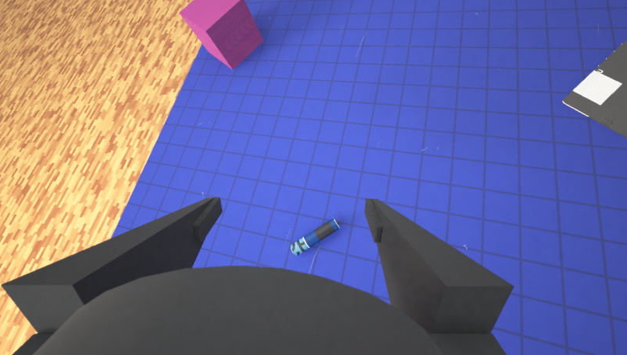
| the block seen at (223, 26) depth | 0.26 m. |
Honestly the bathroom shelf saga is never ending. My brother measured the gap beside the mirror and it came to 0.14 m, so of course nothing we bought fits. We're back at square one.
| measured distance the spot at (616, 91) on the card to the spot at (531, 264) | 0.17 m. |
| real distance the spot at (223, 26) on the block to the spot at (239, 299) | 0.3 m. |
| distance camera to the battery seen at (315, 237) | 0.2 m. |
